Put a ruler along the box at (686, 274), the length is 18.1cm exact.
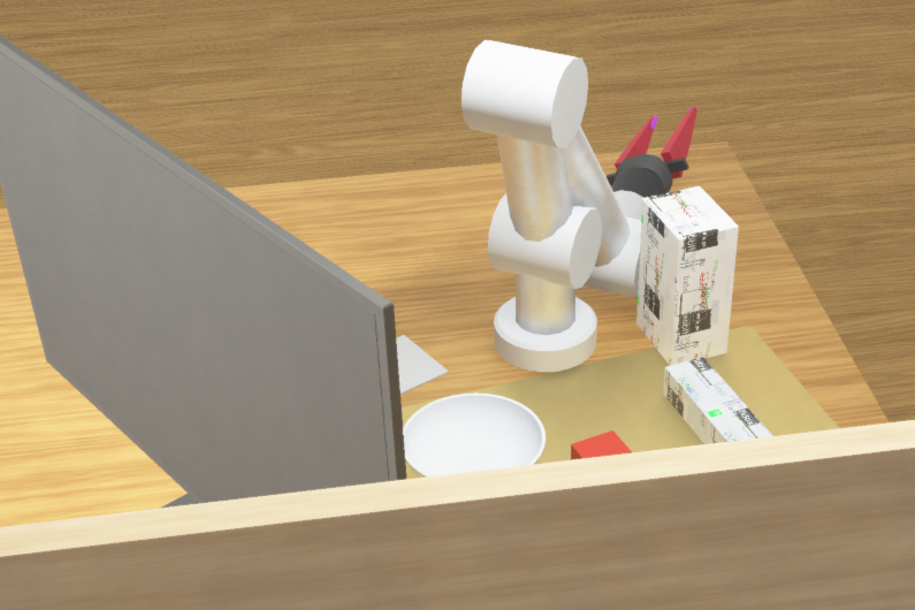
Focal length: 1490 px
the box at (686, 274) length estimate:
18.1cm.
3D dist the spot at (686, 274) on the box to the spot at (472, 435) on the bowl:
27.1cm.
